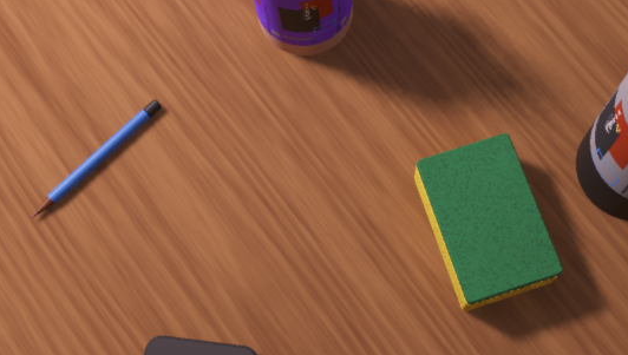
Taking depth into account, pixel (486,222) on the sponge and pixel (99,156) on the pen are 26.1 centimetres apart.
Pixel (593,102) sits 58.6 centimetres from the camera.
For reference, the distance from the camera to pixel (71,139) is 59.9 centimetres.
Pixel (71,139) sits 59.9 centimetres from the camera.
